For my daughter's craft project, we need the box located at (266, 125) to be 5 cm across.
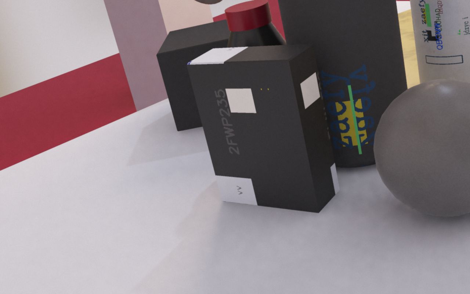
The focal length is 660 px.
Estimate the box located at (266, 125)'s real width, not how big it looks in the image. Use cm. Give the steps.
Distance from the camera ≈ 39.6 cm
Endpoints: (206, 141), (326, 119)
Span in pixels = √((326 − 206)² + (141 − 119)²) = 122 px
True span = distance from the camera × span in pixels ÷ focal length = 39.6 × 122 ÷ 660 = 7.3 cm
